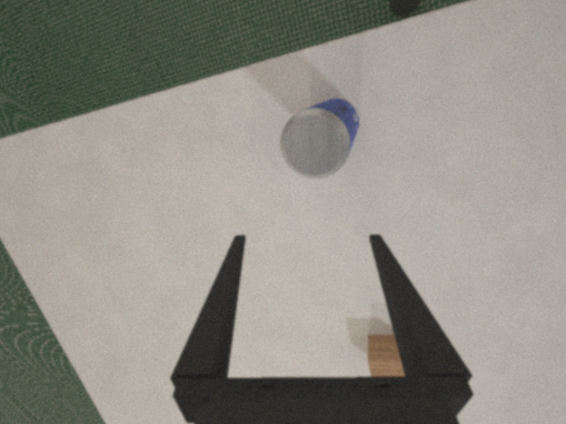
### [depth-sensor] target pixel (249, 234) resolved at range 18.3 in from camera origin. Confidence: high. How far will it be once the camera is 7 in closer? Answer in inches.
Going by the figure you gave, it's 11.3 in.

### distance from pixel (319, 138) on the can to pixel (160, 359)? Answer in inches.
A straight line from pixel (319, 138) on the can to pixel (160, 359) would be 24.1 in long.

